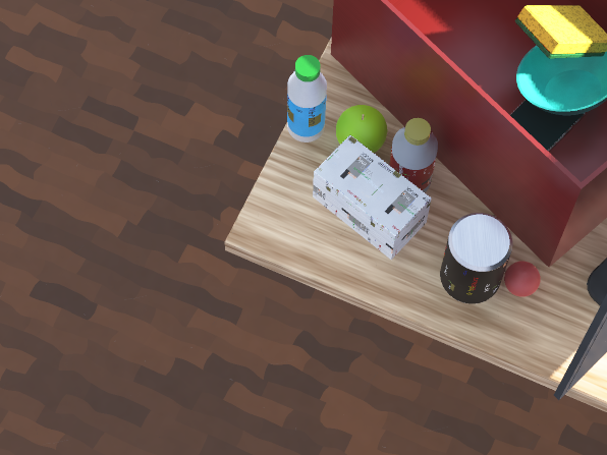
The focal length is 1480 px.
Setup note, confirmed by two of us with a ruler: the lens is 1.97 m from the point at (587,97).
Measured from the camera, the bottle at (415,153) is 1.85 m away.
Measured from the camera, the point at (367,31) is 1.89 m away.
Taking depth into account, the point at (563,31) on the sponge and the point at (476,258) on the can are 0.34 m apart.
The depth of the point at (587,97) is 1.97 m.
